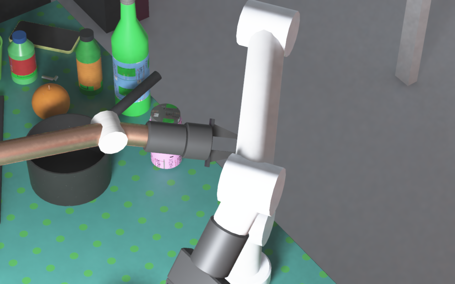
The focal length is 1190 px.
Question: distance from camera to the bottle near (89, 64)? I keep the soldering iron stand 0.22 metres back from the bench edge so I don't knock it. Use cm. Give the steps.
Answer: Actual size ≈ 5.3 cm
Edges: (76, 63), (101, 61)
Apparent size = √((101 - 76)² + (63 - 61)²) = 25 px
Depth = focal length × actual size / apparent size = 1190 × 5.3 / 25 = 252.3 cm
